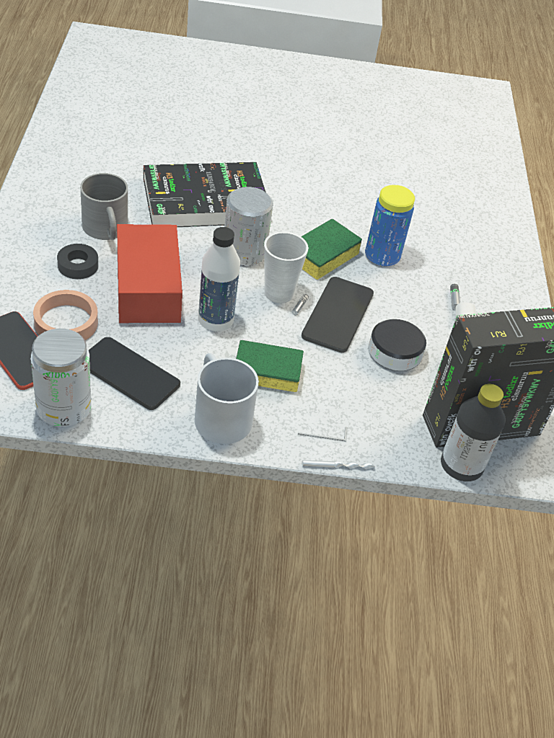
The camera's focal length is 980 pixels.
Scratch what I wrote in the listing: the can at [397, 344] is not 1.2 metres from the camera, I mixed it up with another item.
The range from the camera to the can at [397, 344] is 1.47 metres.
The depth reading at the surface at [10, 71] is 3.33 metres.
